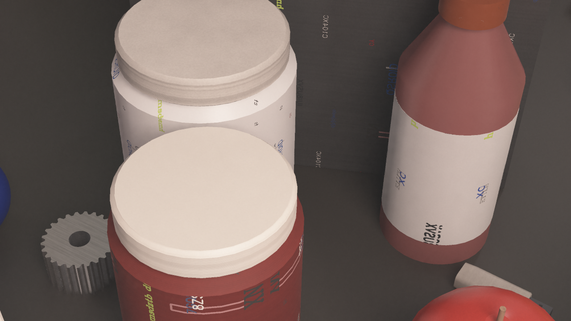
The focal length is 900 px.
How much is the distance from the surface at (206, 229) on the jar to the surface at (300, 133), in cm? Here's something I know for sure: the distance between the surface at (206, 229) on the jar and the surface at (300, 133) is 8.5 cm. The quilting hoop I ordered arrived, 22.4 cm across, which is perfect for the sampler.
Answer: 8.5 cm
